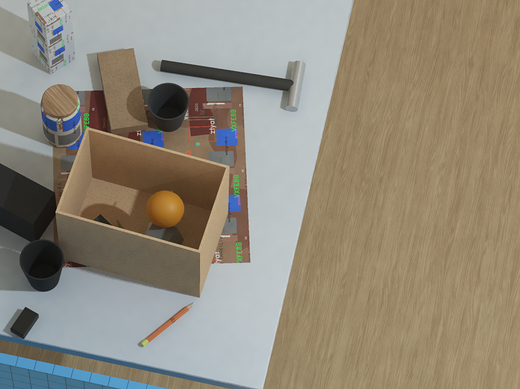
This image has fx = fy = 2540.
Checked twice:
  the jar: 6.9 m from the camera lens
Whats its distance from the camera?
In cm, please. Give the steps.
Depth ≈ 690.0 cm (as stated)
So the depth is 690.0 cm.
